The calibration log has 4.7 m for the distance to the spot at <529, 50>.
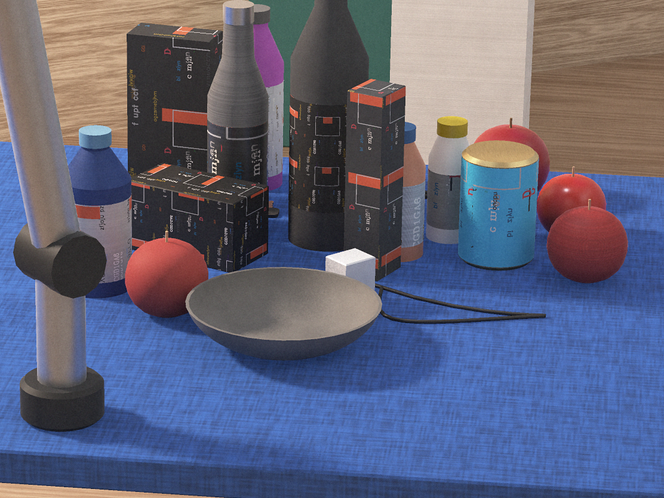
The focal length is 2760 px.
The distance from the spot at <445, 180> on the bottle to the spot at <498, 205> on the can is 0.09 m.
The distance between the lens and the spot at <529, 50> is 4.7 m.
